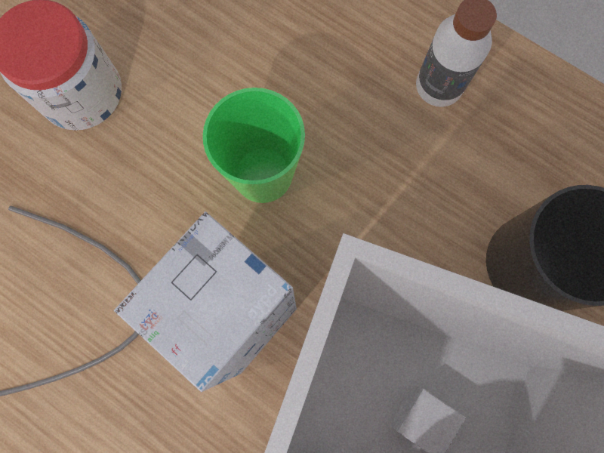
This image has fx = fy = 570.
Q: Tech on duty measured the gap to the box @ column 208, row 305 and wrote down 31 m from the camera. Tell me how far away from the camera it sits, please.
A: Roughly 30.8 centimeters. The 31 m figure must have the wrong number or unit.
